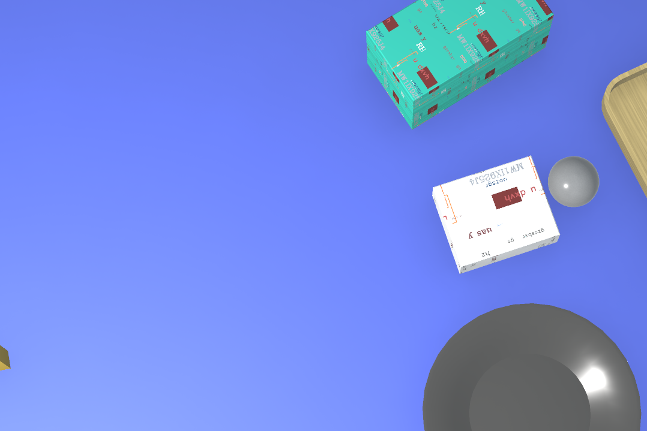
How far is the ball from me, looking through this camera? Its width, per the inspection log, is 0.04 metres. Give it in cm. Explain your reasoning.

True span ~ 4.0 cm (given)
Edges: (555, 199), (591, 164)
Span in pixels = sqrt((591 - 555)**2 + (199 - 164)**2) = 50 px
Focal length ~ 1720 px
Distance = focal length * true span / span in pixels = 1720 * 4.0 / 50 = 137.6 cm
